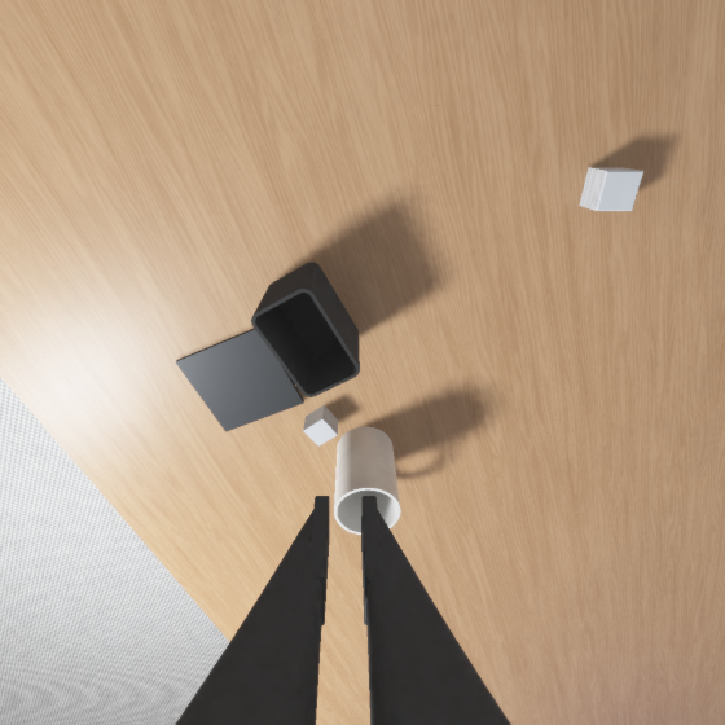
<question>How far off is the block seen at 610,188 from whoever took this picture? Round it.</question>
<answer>35 cm</answer>
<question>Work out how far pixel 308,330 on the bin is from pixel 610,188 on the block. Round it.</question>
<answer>29 cm</answer>
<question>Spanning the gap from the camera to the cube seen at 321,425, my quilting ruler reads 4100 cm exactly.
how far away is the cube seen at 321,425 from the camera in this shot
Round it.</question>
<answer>4100 cm can't be right. It looks like about 46 cm.</answer>
